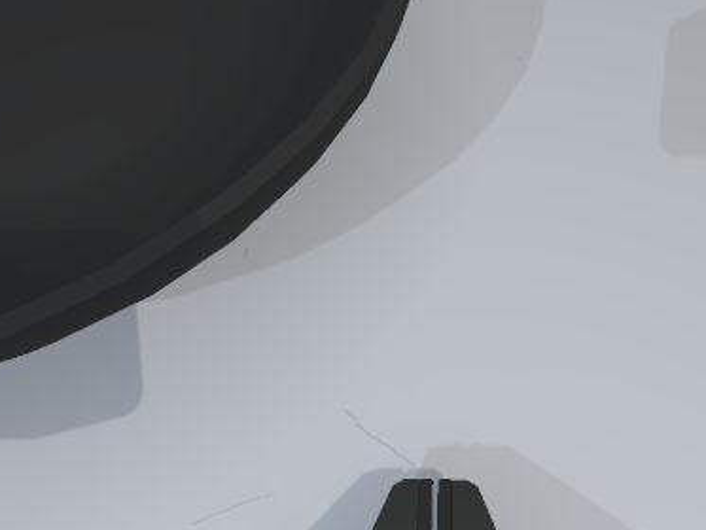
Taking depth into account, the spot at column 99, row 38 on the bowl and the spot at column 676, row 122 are 146 mm apart.
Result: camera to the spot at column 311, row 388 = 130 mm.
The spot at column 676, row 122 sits 150 mm from the camera.
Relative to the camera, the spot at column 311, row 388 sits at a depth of 130 mm.
